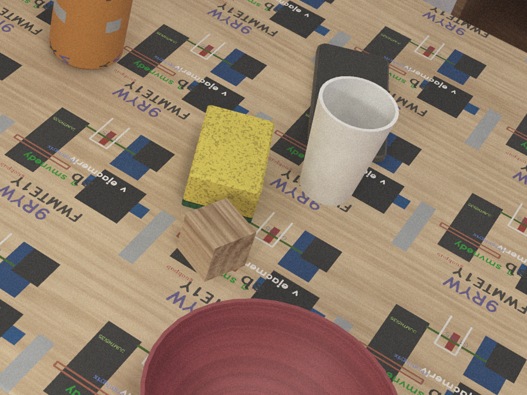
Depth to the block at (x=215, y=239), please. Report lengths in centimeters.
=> About 91.2 centimeters
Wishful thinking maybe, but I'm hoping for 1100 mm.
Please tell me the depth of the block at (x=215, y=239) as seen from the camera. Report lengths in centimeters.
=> About 91.2 centimeters
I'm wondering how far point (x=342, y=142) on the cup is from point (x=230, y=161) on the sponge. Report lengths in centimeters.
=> About 9.6 centimeters
